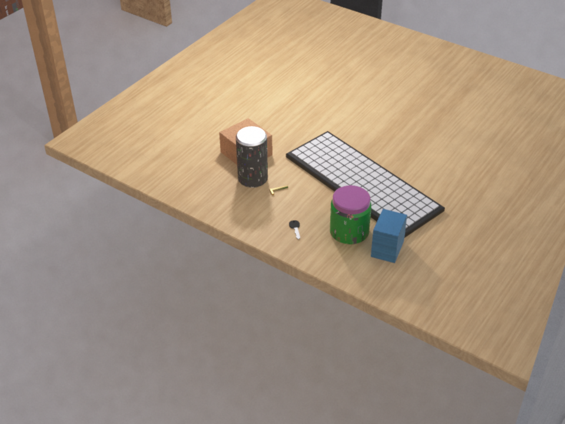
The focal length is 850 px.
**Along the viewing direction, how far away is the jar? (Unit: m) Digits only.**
1.65

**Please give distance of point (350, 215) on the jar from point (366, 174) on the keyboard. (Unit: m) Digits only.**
0.22

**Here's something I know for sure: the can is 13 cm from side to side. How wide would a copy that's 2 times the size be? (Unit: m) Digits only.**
0.26

